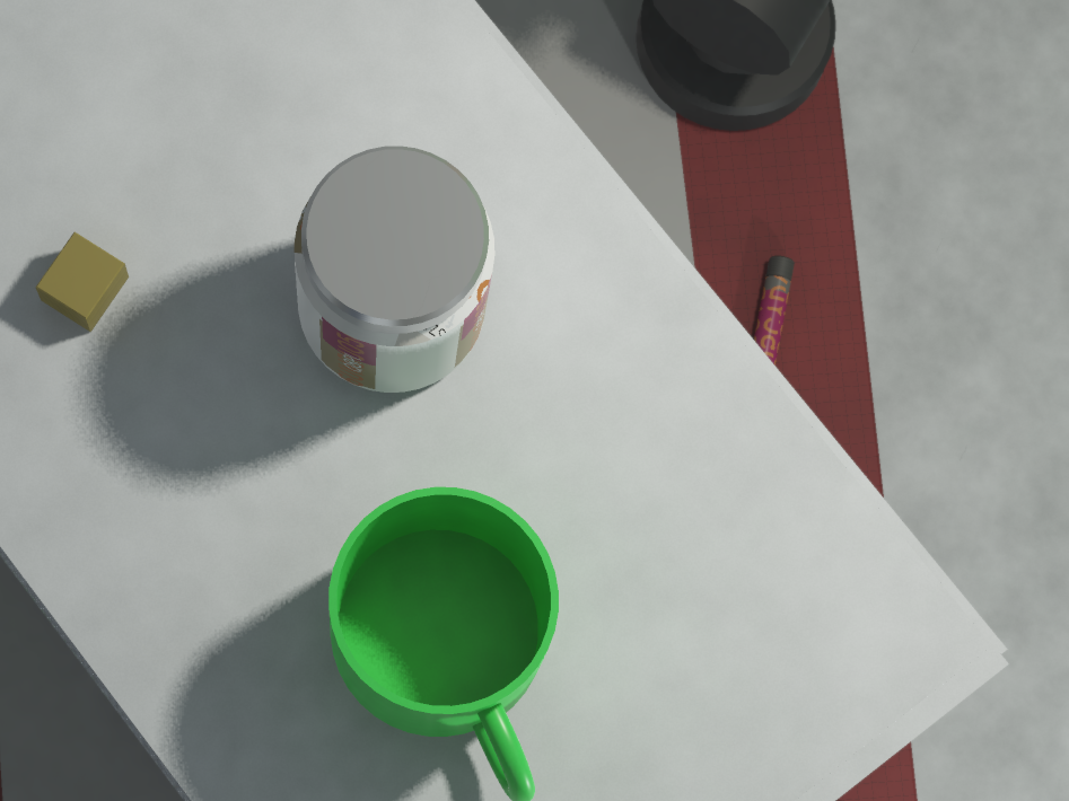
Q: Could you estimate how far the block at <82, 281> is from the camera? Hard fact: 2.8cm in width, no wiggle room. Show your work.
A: Real span: about 2.8 cm, as given
Edges: (53, 261), (110, 301)
Span in pixels = sqrt((110 - 53)^2 + (301 - 261)^2) = 70 px
Focal length: about 2750 px
Distance from the camera = focal length * real span / span in pixels = 2750 * 2.8 / 70 = 110.0 cm
